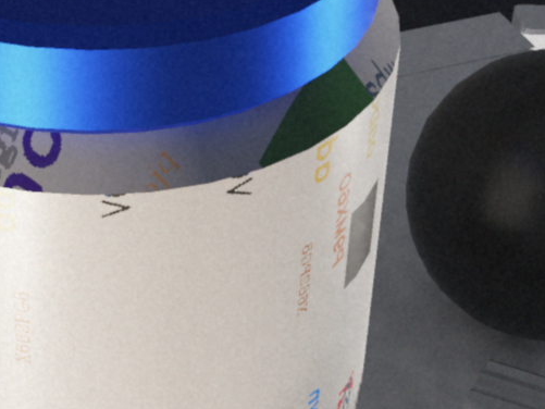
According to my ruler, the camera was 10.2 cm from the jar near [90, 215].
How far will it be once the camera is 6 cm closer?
4.2 cm.

